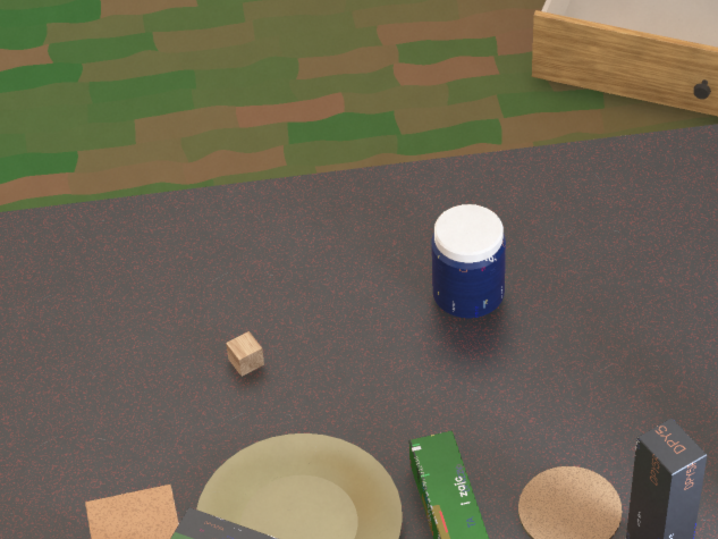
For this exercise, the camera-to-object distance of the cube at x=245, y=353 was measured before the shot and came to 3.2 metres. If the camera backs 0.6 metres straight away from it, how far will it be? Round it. 3.8 metres
